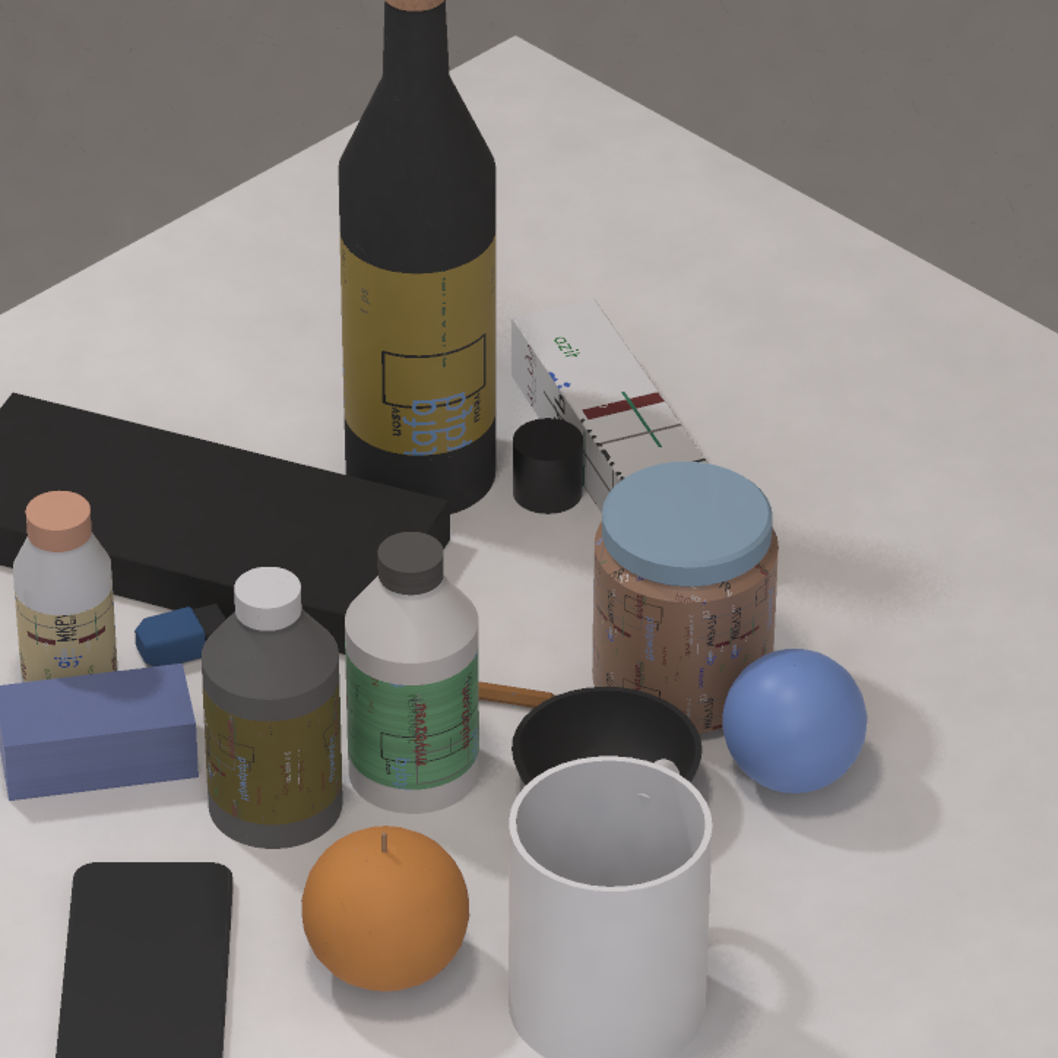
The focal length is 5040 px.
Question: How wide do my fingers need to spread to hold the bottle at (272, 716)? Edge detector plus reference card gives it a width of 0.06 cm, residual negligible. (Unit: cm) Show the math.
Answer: 0.06 cm can't be right, so I'll go by the picture.
Distance ≈ 229.5 cm
Endpoints: (204, 709), (340, 706)
Size in pixels = √((340 − 204)² + (709 − 706)²) = 136 px
Physical size = distance × size in pixels ÷ focal length = 229.5 × 136 ÷ 5040 = 6.2 cm
